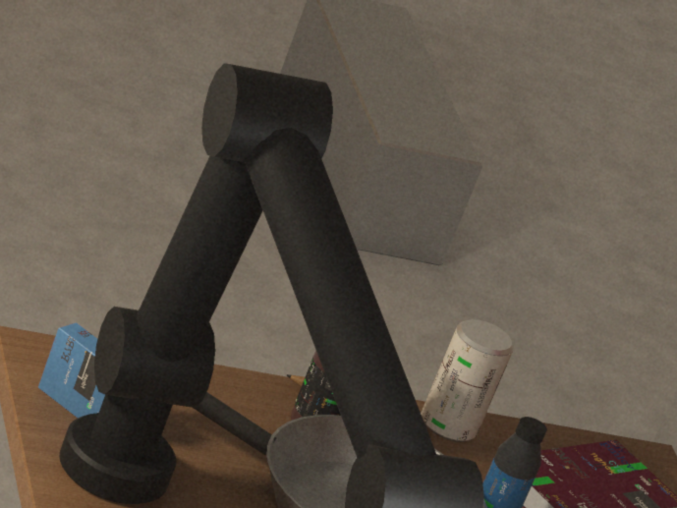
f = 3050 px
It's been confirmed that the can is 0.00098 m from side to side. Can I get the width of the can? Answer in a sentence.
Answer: That 0.00098 m doesn't fit this picture. I'd estimate 0.06 m.
